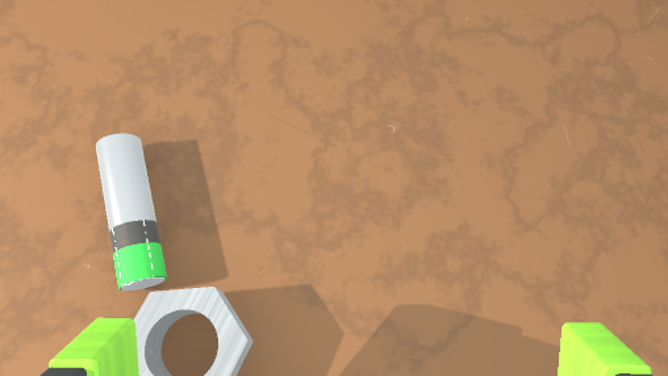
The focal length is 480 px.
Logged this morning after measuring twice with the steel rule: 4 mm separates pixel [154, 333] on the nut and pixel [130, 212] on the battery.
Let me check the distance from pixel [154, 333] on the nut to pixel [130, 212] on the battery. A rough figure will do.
About 4 cm, going by the photo. Is 4 mm a typo?
